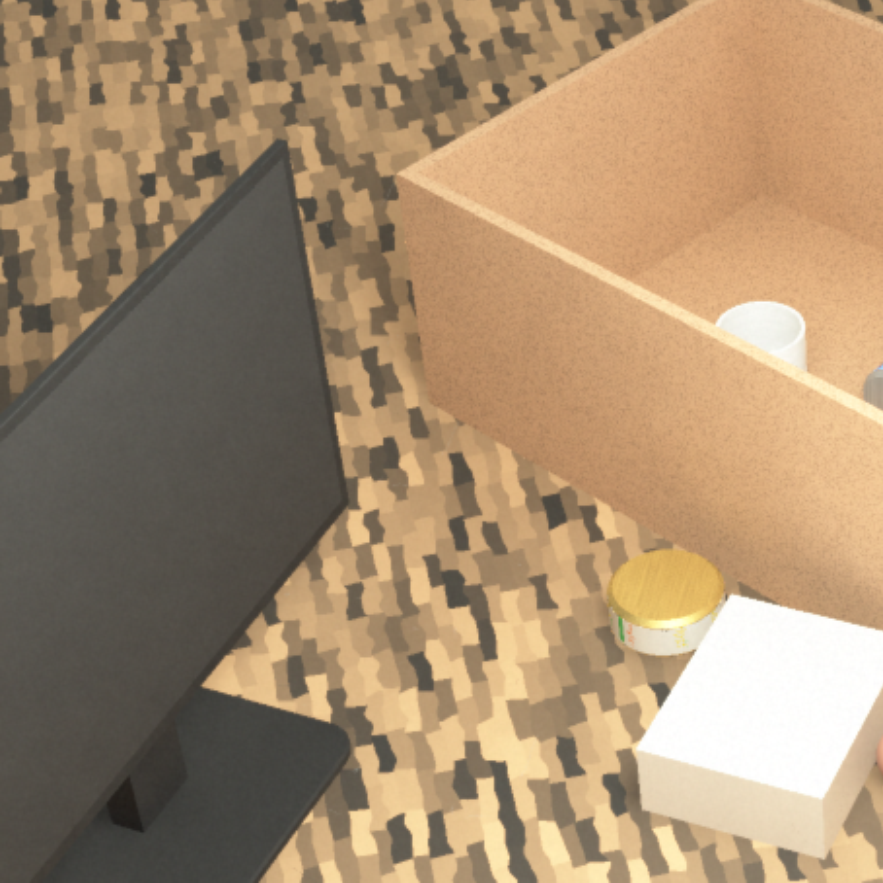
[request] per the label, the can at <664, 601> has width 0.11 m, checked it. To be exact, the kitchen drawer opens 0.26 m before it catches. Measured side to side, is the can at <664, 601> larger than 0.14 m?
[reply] No.
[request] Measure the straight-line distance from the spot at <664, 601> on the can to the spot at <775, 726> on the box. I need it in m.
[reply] Roughly 0.23 m.
